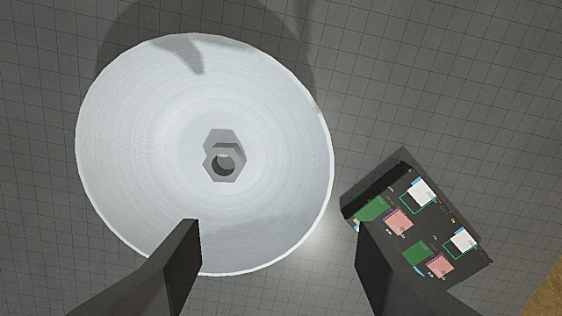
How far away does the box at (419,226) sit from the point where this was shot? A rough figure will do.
approximately 9 inches
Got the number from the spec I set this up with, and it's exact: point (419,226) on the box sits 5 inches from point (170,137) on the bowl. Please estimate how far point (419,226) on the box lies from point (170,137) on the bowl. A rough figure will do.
5 inches
